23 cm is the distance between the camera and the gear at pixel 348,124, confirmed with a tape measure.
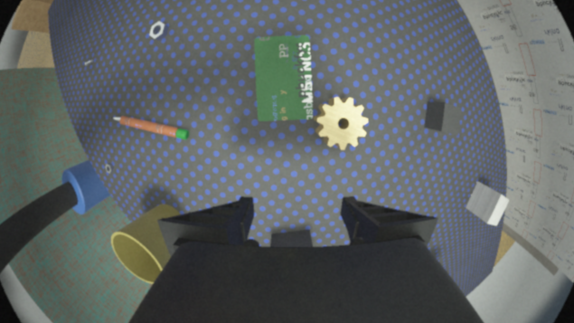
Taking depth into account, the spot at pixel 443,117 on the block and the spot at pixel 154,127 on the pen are 43 cm apart.
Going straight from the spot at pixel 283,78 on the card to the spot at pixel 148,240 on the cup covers 28 cm.
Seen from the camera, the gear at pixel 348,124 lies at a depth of 23 cm.
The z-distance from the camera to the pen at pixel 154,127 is 24 cm.
